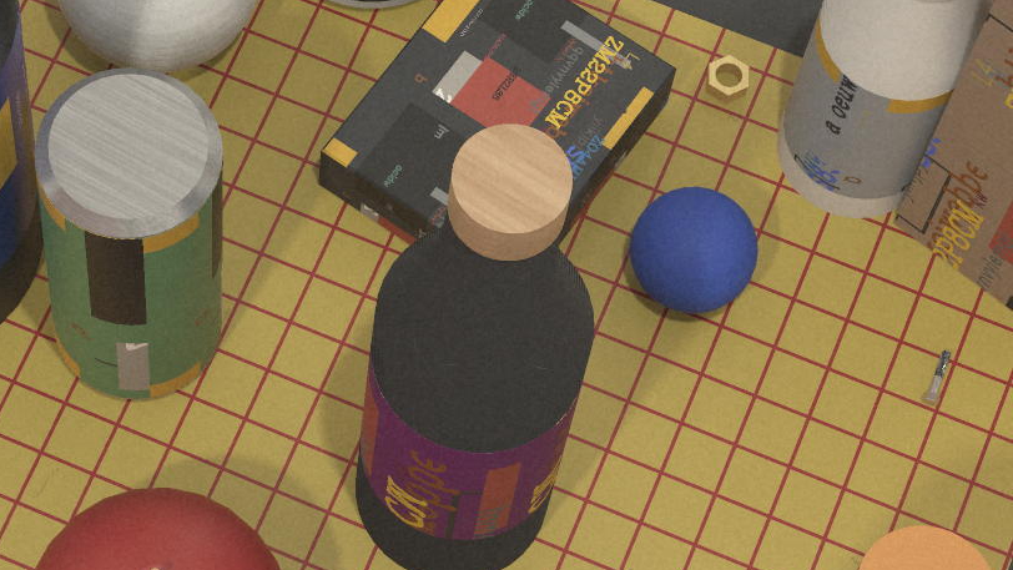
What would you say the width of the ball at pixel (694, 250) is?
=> 3.9cm
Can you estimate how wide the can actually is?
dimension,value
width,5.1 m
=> It looks closer to 5.1cm, so I'd double-check that 5.1 m.
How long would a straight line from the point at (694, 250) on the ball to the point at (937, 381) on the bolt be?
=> 9.1cm
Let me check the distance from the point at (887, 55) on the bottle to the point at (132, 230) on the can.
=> 23.1cm
